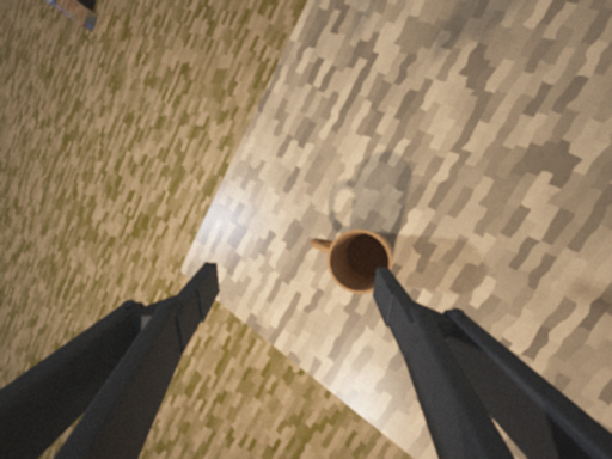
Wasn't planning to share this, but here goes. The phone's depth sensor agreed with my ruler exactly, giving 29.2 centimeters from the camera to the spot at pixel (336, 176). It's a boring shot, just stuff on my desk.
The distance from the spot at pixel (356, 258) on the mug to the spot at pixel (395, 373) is 12.5 centimeters.
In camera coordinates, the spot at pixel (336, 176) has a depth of 29.2 centimeters.
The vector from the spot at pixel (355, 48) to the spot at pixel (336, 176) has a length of 14.7 centimeters.
